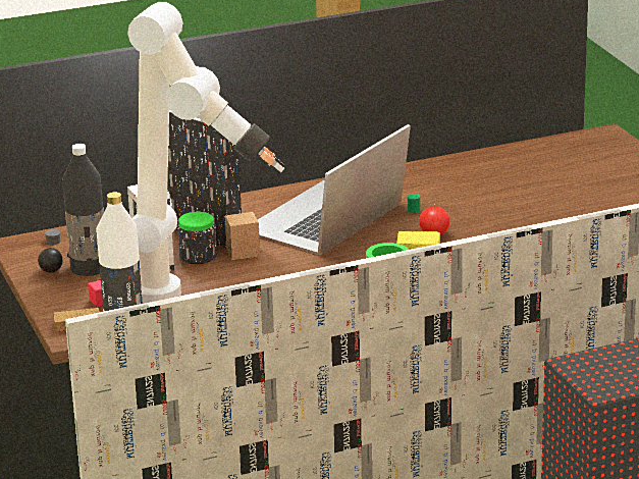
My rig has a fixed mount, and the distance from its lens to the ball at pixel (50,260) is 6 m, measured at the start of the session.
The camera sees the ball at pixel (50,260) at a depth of 6 m.
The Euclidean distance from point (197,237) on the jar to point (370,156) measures 0.61 m.
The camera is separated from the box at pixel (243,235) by 6.06 m.
